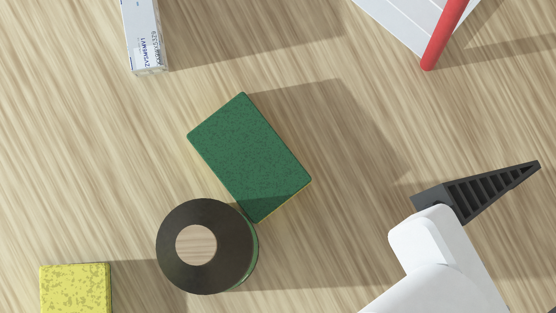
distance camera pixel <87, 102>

6.6 feet

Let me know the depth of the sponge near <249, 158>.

6.5 feet

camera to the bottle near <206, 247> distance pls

5.6 feet

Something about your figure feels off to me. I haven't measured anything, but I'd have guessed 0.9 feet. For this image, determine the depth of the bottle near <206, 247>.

5.6 feet

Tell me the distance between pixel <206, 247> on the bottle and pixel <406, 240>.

0.7 feet

